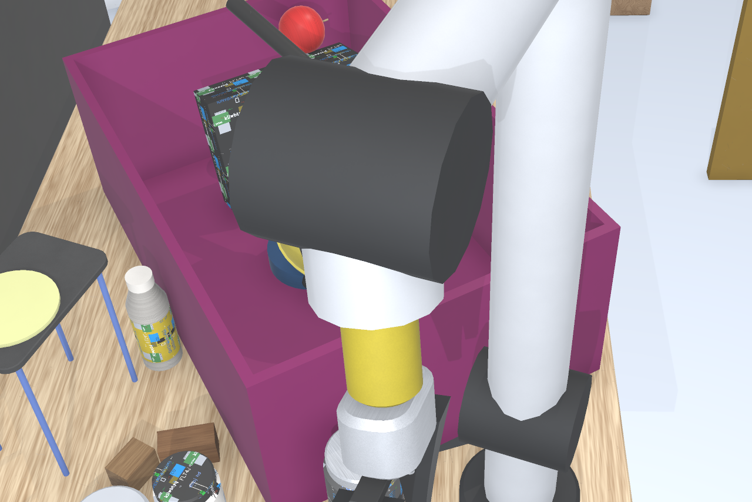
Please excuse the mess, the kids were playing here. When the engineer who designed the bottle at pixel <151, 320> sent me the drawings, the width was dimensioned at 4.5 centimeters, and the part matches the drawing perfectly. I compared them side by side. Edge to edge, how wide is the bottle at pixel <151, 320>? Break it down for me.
True size = 4.5 cm (from the question)
Answer: 4.5 cm
